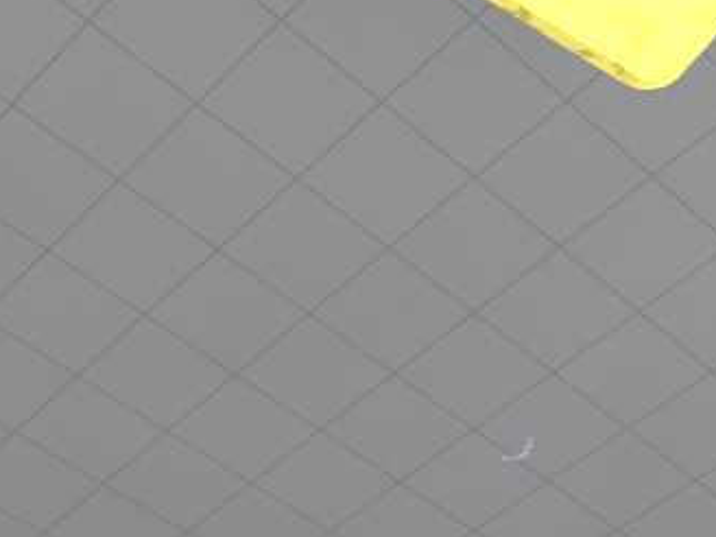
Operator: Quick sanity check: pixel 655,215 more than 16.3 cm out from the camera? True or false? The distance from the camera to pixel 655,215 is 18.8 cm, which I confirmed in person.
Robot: True
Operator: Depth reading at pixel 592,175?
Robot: The camera is 18.4 cm from pixel 592,175.
